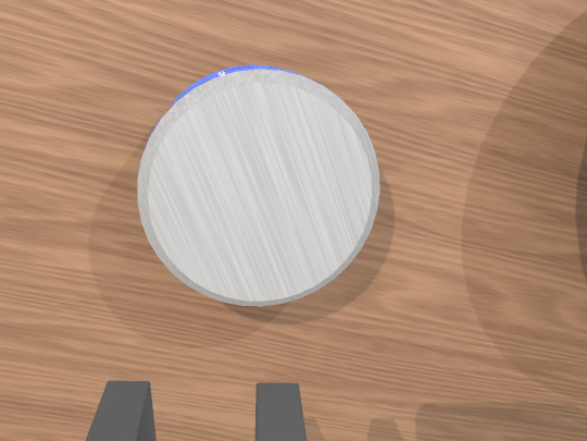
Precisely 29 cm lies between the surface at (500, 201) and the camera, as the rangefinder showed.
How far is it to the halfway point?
It works out to 14.5 cm.
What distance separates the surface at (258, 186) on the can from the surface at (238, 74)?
4.3 cm
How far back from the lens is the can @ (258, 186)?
The depth is 22.7 cm.
